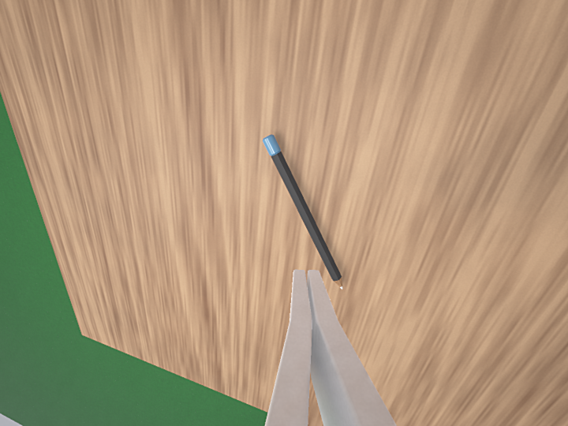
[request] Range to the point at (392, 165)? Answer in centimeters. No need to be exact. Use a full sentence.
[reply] The camera sees the point at (392, 165) at a depth of 16 centimeters.
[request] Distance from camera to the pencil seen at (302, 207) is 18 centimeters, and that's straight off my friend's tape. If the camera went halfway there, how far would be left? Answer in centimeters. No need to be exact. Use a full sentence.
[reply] It works out to 9 centimeters.
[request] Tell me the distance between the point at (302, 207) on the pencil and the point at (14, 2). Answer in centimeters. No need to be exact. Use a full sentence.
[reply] The straight-line distance between the point at (302, 207) on the pencil and the point at (14, 2) is 26 centimeters.
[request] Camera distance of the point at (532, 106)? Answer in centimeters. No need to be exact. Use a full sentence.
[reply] Measured from the camera, the point at (532, 106) is 13 centimeters away.
